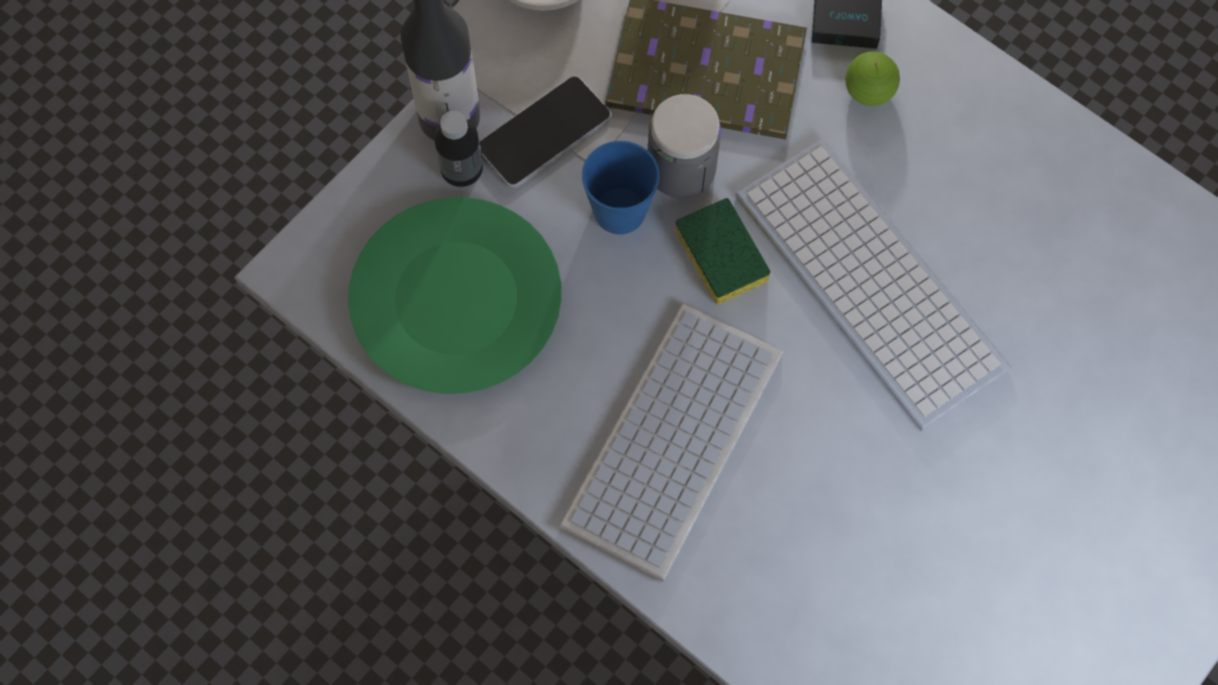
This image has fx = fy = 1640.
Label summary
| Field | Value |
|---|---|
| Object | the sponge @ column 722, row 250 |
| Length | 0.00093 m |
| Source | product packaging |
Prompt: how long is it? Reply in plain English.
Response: 0.00093 m can't be right. It looks like about 0.11 m.

